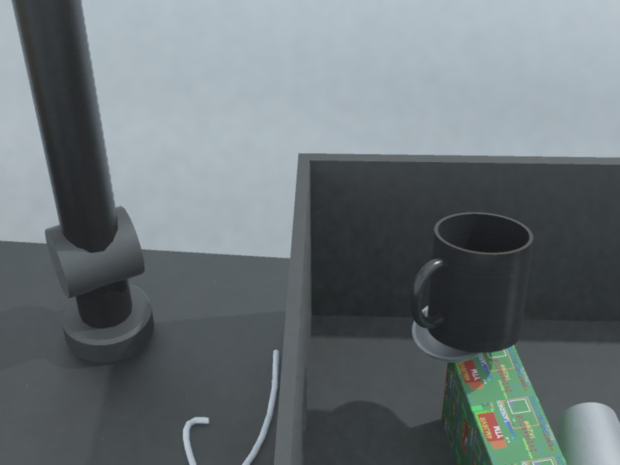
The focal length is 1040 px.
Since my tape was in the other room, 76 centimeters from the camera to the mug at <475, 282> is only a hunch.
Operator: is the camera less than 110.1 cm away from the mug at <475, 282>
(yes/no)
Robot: yes
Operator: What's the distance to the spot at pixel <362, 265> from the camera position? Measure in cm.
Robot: 112
